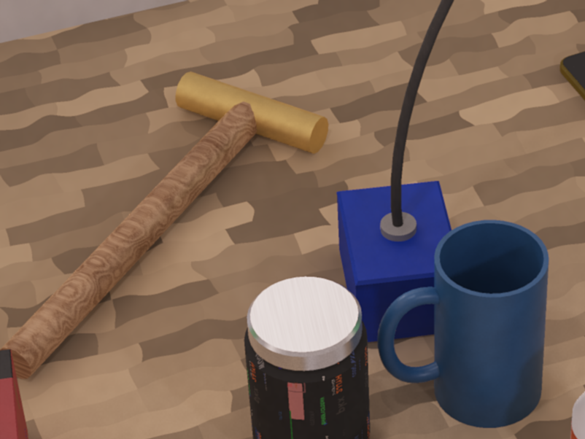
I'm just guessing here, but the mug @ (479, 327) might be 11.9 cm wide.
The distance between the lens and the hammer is 135.3 cm.
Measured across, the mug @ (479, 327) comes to 9.7 cm.
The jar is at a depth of 114.9 cm.
